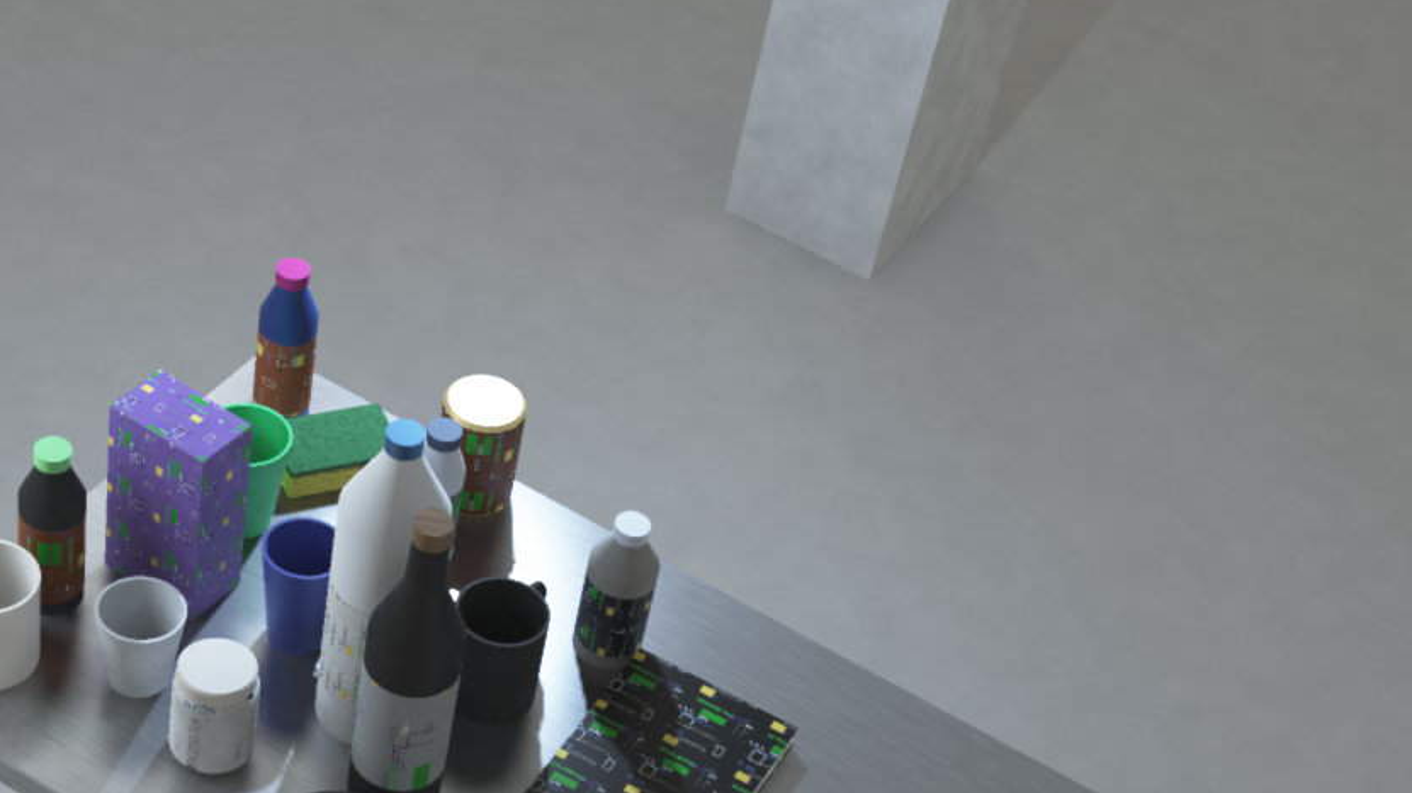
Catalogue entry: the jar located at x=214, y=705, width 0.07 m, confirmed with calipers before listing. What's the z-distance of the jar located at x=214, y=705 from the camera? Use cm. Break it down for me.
Actual size ≈ 7.0 cm (given)
Edges: (173, 703), (257, 708)
Size in pixels = sqrt((257 - 173)^2 + (708 - 703)^2) = 84 px
Focal length ≈ 2690 px
Depth = focal length * actual size / size in pixels = 2690 * 7.0 / 84 = 224.2 cm
